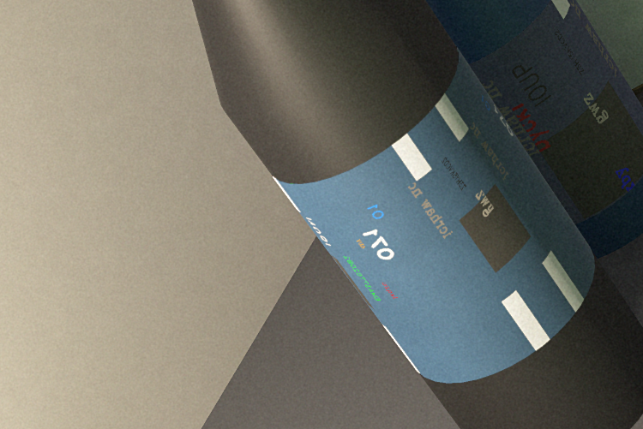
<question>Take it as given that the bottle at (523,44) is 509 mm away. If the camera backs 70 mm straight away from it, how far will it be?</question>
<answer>579 mm.</answer>
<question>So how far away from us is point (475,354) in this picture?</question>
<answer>462 mm.</answer>
